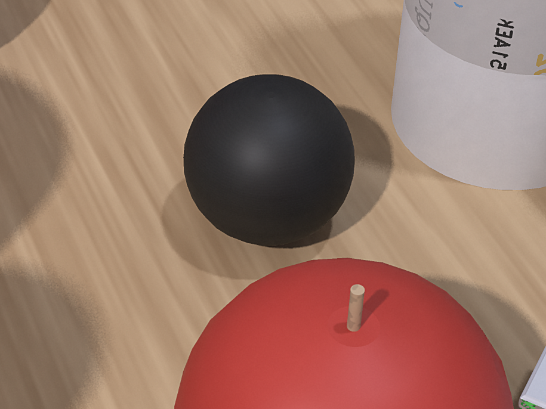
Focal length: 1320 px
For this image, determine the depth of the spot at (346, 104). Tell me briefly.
The spot at (346, 104) is at a depth of 377 mm.
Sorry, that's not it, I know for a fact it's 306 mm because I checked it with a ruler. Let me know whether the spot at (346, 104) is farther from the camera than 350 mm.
Nope
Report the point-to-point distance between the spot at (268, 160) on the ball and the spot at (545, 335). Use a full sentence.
The direct distance between the spot at (268, 160) on the ball and the spot at (545, 335) works out to 65 mm.
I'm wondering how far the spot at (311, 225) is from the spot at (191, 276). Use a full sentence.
The 3D distance between the spot at (191, 276) and the spot at (311, 225) comes to 28 mm.
